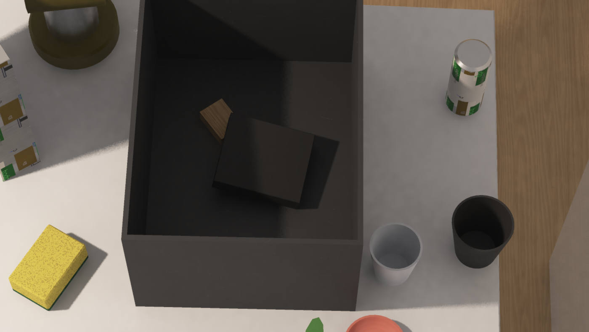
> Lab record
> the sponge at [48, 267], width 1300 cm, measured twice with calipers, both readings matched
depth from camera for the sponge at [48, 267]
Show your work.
1300 cm can't be right, so I'll go by the picture.
True size ≈ 7.1 cm
Edges: (28, 252), (70, 283)
Size in pixels = √((70 - 28)² + (283 - 252)²) = 52 px
Focal length ≈ 1550 px
Distance from the camera = focal length · true size / size in pixels = 1550 · 7.1 / 52 = 211.6 cm
